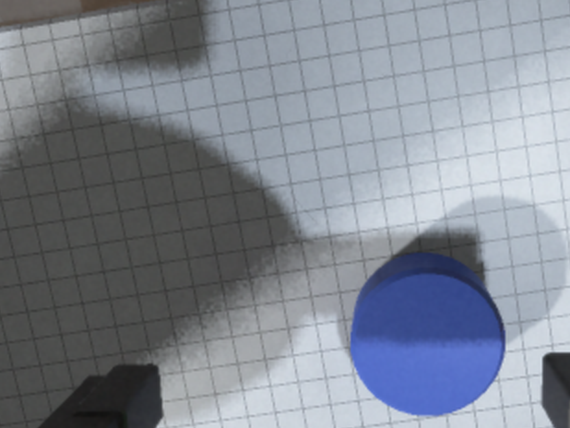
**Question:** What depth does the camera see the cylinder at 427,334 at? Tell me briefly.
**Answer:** I'd estimate 17.3 centimetres.

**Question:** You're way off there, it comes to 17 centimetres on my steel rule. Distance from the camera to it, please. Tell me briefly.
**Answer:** That's 17 centimetres.

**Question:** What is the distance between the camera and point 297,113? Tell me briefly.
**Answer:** That's 18.5 centimetres.

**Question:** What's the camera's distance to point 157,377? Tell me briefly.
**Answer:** That's 12.9 centimetres.

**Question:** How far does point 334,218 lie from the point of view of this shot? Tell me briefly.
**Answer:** The camera is 18.9 centimetres from point 334,218.

